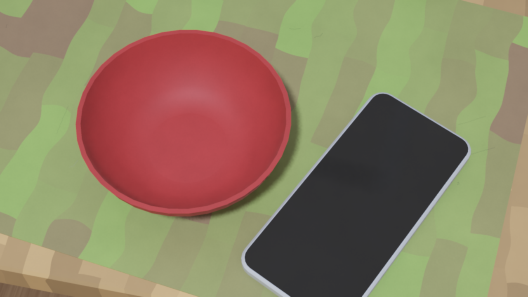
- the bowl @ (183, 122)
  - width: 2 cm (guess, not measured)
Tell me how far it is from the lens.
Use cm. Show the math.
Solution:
True span: about 13.2 cm
Opposite edges: (75, 123), (291, 123)
Span in the image = 291 - 75 = 216 px
Focal length: about 900 px
Distance from the camera = focal length * true span / span in the image = 900 * 13.2 / 216 = 55.0 cm
